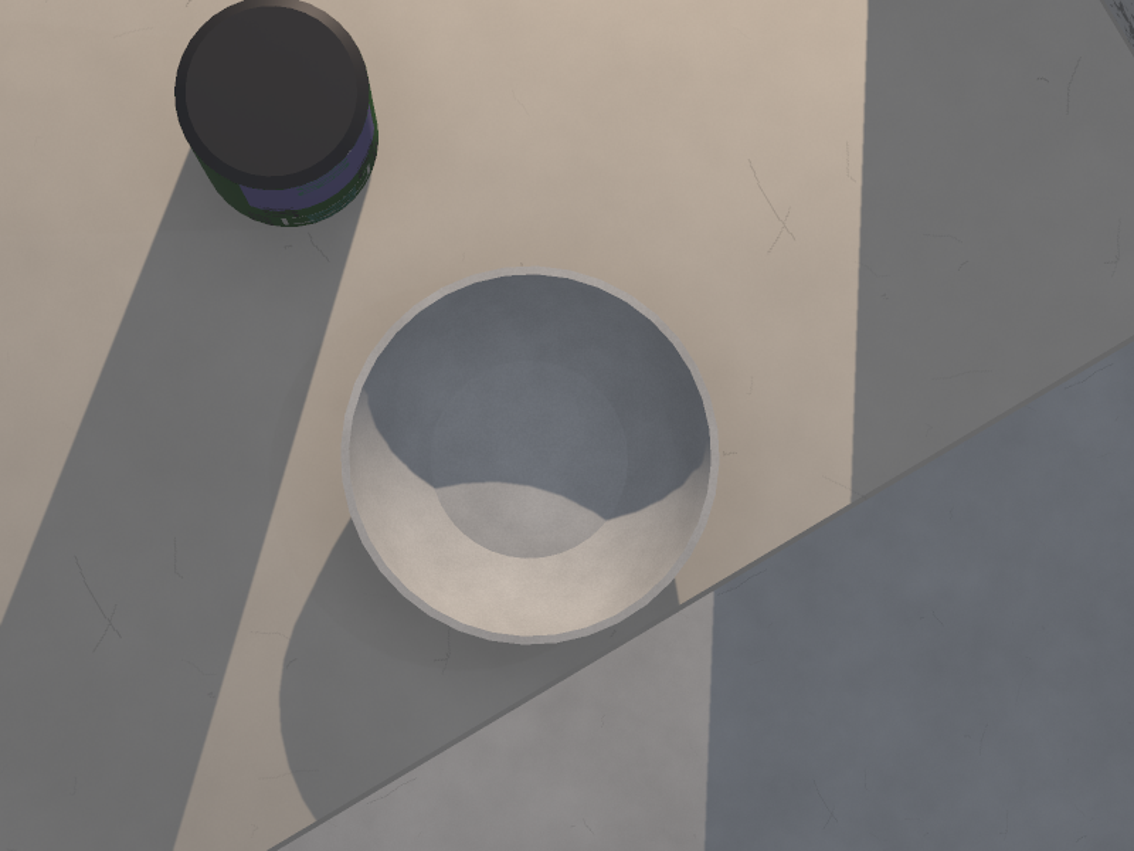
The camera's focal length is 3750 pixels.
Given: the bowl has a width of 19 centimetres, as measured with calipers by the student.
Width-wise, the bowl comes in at 19 centimetres.
